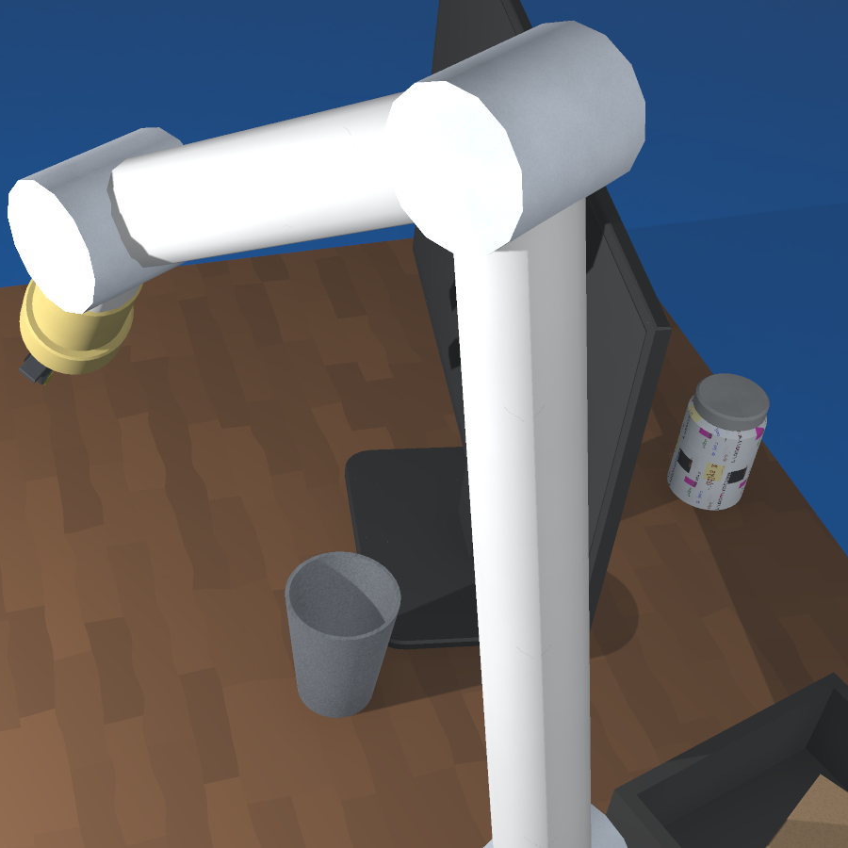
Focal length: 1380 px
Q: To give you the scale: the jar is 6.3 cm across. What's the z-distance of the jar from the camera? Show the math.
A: Real size = 6.3 cm (as stated)
Edges: (681, 429), (755, 454)
Size in the image = sqrt((755 - 681)^2 + (454 - 429)^2) = 78 px
Distance from the camera = focal length * real size / size in the image = 1380 * 6.3 / 78 = 111.5 cm
